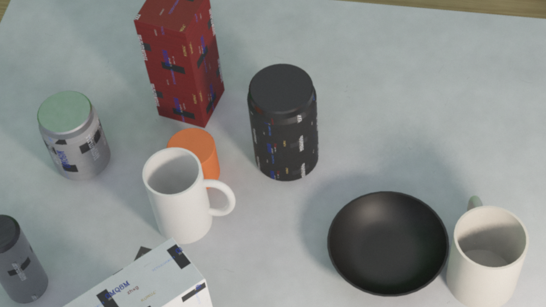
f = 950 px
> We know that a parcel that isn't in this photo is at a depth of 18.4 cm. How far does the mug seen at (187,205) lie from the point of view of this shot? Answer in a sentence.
The camera depth at the mug seen at (187,205) is 115.8 cm.
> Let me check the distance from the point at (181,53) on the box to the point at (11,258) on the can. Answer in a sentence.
The vector from the point at (181,53) on the box to the point at (11,258) on the can has a length of 32.8 cm.
